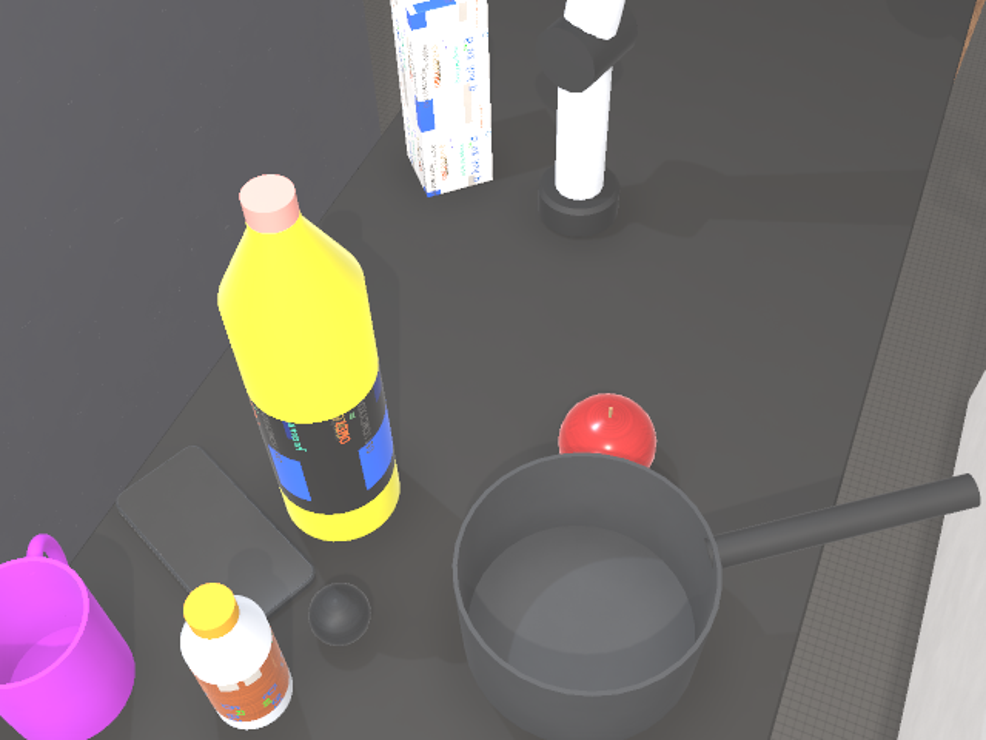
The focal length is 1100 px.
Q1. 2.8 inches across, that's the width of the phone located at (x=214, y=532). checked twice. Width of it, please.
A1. 2.8 inches.

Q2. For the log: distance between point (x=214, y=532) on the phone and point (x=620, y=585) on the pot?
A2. 10.9 inches.

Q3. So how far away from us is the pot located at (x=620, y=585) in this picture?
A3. 28.5 inches.

